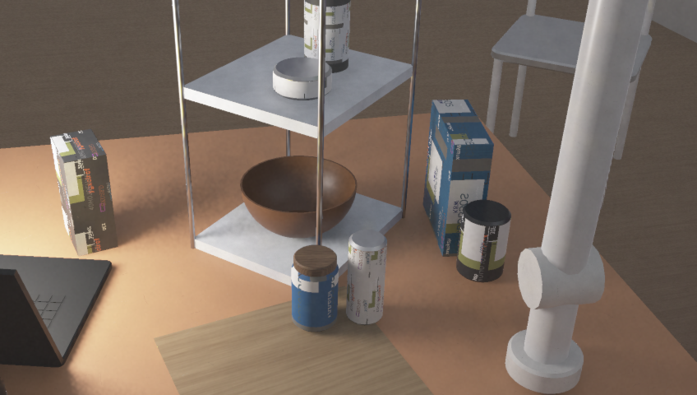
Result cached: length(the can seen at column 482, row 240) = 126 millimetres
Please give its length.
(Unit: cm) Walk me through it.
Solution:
Physical size = 12.6 cm (from the question)
There's nothing to calculate: the length is 12.6 cm.
